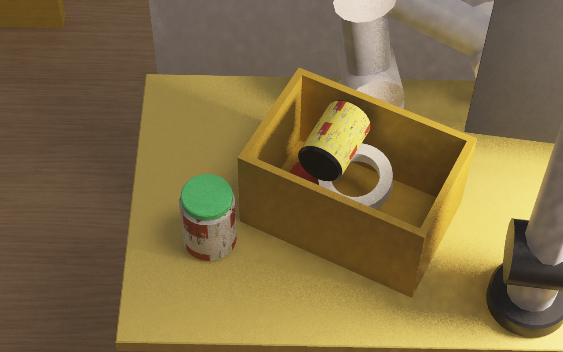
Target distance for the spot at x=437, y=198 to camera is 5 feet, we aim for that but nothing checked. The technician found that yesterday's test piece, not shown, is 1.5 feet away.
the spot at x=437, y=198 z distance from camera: 5.3 feet
